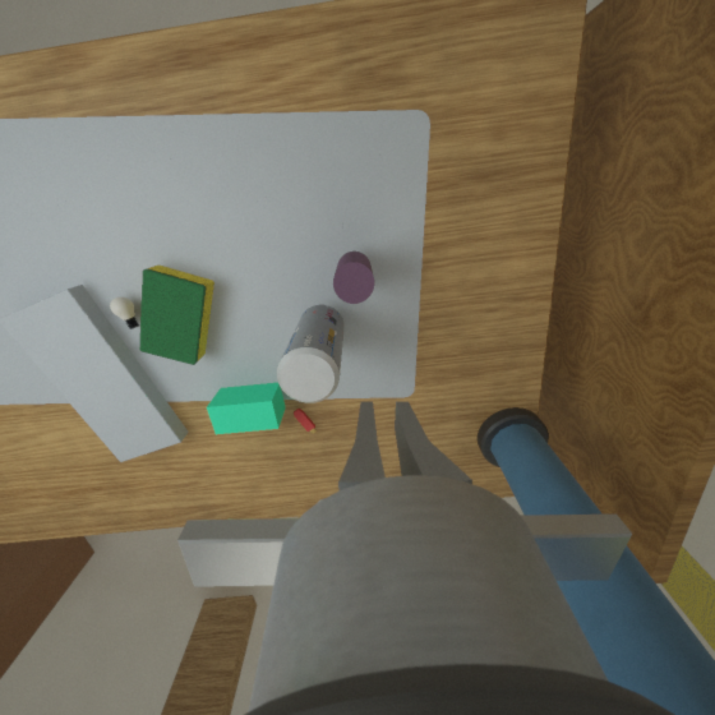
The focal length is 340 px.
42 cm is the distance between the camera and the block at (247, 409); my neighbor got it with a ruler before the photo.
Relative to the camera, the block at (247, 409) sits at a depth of 42 cm.
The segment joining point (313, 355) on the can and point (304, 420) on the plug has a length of 21.4 cm.
